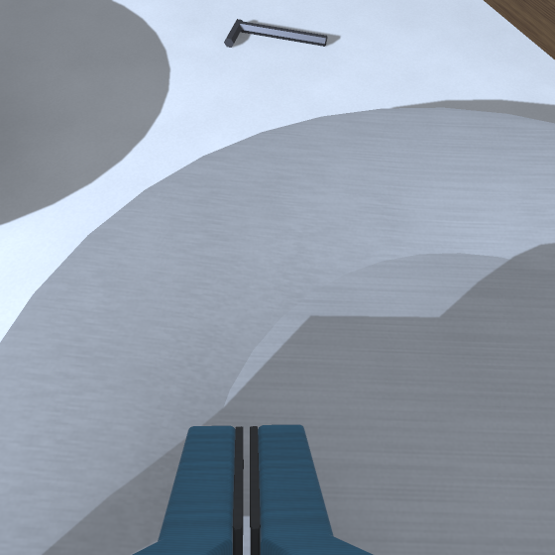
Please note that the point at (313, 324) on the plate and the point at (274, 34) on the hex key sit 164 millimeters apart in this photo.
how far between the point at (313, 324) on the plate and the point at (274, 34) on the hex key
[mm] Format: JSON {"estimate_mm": 164}
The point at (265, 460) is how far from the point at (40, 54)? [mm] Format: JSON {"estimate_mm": 222}
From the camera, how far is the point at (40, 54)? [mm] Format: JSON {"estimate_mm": 240}
